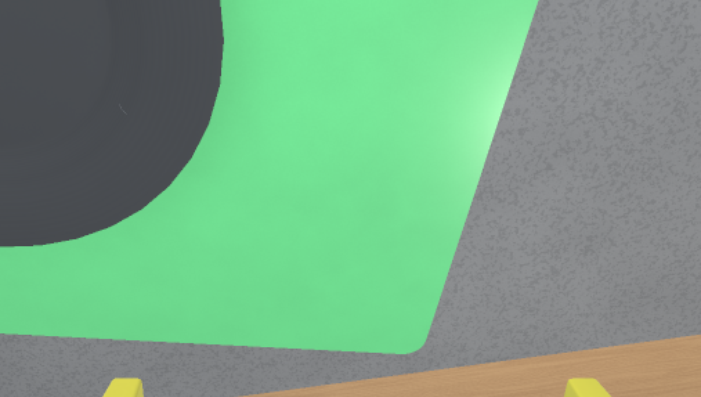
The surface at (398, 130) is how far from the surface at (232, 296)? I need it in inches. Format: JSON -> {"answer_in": 4.5}
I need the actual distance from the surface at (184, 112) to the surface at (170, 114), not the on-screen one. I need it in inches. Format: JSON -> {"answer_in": 0.2}
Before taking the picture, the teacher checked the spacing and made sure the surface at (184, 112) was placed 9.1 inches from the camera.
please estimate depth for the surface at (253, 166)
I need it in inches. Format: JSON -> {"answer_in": 10.3}
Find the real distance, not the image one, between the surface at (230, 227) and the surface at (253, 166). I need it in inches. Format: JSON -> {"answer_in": 1.3}
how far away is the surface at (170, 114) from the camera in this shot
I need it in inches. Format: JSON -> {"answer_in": 9.1}
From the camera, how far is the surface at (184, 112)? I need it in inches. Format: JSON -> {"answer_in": 9.1}
